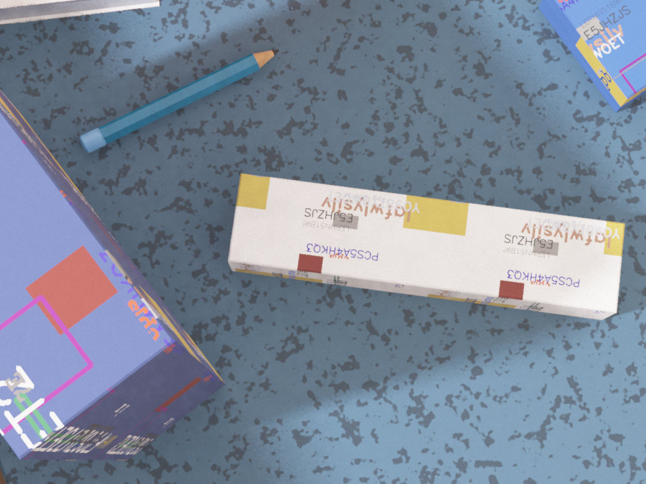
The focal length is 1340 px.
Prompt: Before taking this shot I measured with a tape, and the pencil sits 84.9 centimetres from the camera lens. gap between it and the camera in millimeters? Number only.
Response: 849

